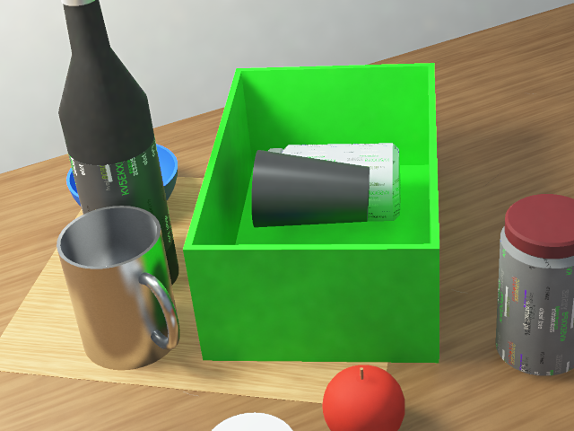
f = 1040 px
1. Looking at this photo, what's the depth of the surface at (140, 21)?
The surface at (140, 21) sits about 134 centimetres away.
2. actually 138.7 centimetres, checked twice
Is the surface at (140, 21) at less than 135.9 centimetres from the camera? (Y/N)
N
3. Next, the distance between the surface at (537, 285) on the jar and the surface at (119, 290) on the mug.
33.9 centimetres
